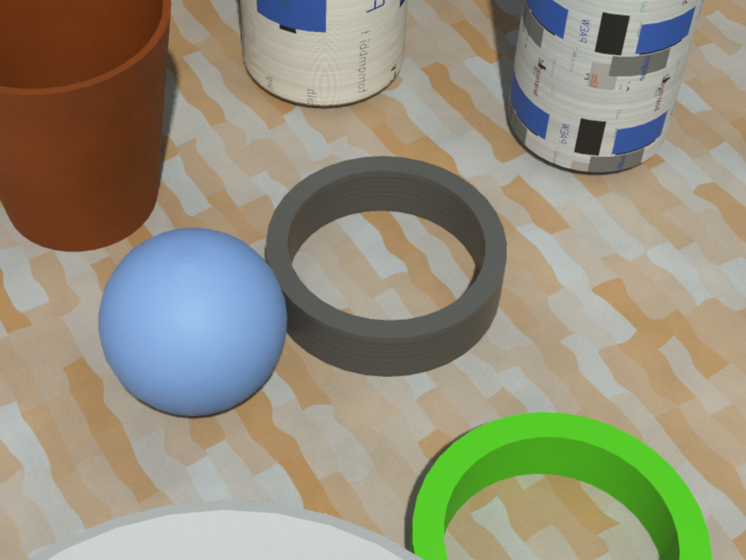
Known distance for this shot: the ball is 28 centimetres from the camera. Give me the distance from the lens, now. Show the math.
Depth = 28.0 cm (as stated)
No estimate is needed, so the answer is 28.0 cm.
